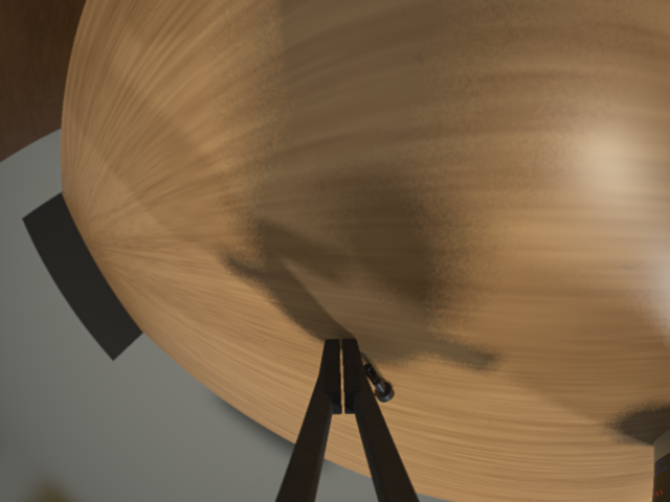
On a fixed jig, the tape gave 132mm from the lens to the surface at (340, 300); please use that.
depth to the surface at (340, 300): 132mm
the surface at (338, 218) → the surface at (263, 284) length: 80mm
